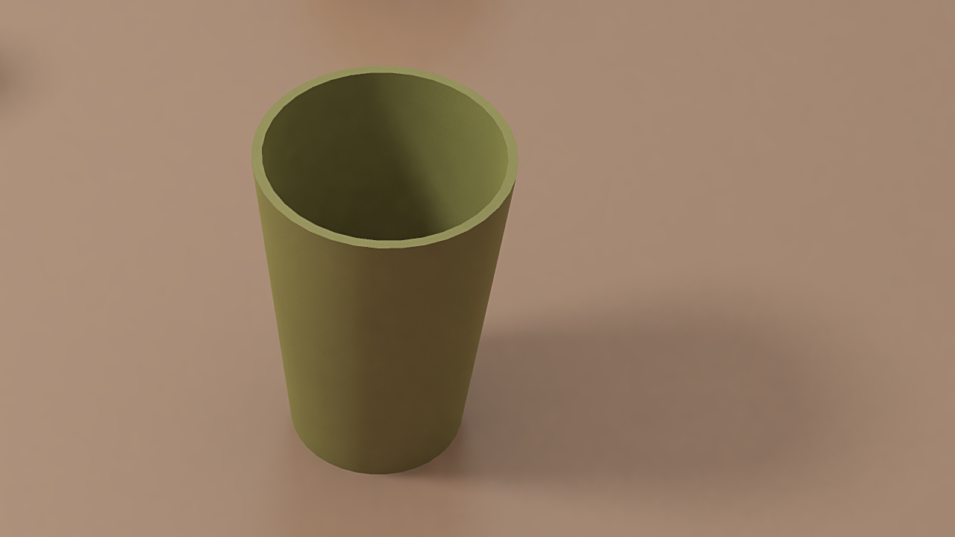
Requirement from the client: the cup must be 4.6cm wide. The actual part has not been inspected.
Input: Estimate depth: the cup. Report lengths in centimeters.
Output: 83cm
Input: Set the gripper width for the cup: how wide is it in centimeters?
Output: 6.8cm
